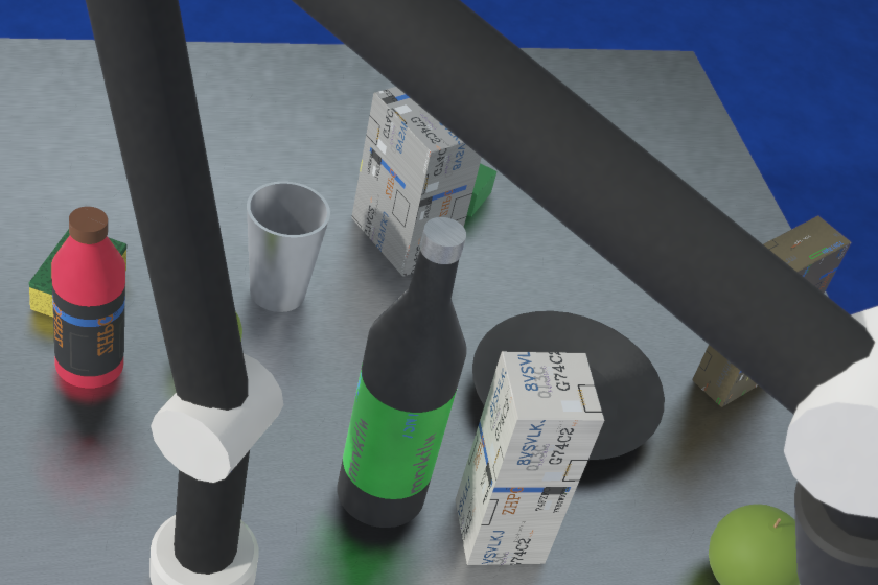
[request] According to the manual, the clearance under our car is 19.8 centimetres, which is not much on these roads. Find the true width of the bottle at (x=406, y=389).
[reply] 7.3 centimetres.
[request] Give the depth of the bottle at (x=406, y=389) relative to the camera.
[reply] 104.3 centimetres.
